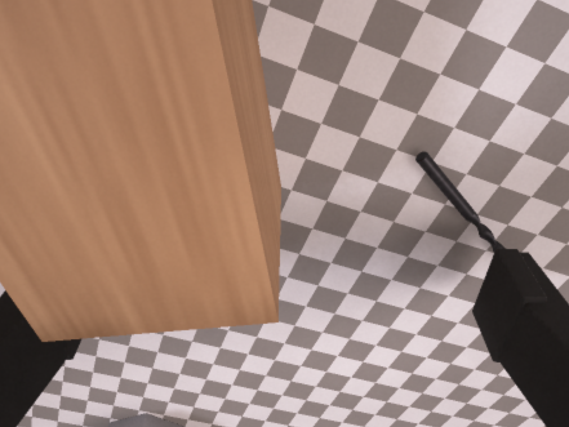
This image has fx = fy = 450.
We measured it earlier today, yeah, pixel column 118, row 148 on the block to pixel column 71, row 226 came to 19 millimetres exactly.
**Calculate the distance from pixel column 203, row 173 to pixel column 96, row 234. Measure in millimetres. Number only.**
24

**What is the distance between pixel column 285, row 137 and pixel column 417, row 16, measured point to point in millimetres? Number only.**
44

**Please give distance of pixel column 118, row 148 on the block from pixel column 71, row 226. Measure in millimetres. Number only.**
19

